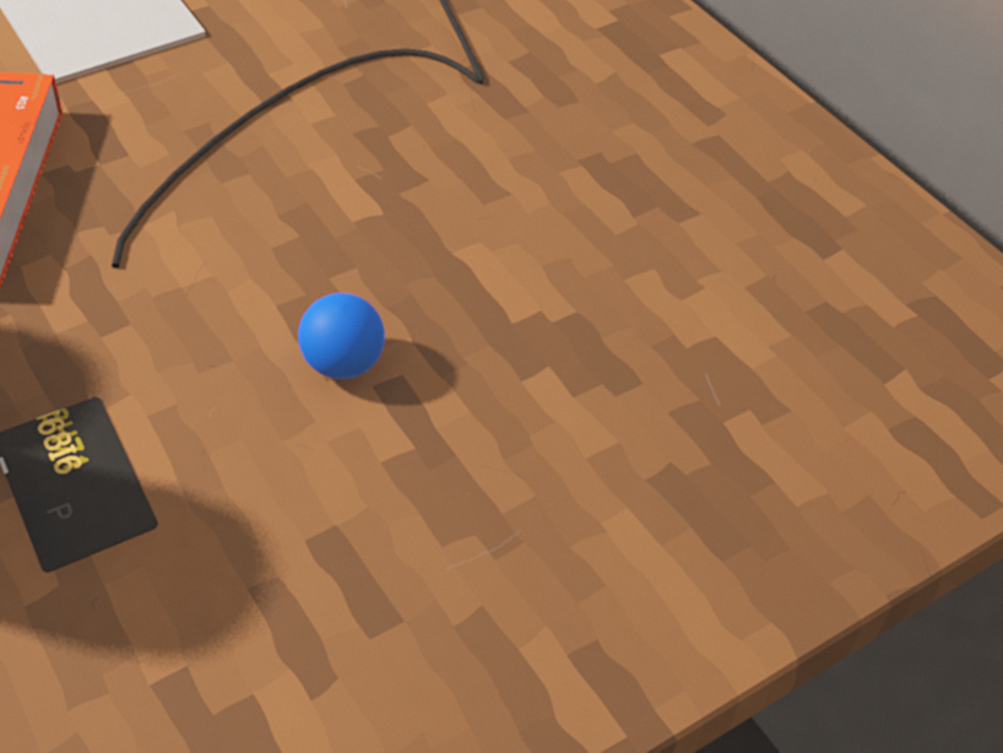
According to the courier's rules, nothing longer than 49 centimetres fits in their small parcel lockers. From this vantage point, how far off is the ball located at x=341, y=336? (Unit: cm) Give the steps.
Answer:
Physical span ≈ 4.2 cm
Endpoints: (298, 336), (384, 336)
Apparent span = 384 − 298 = 86 px
Focal length ≈ 1390 px
Depth = focal length × physical span / apparent span = 1390 × 4.2 / 86 = 67.9 cm
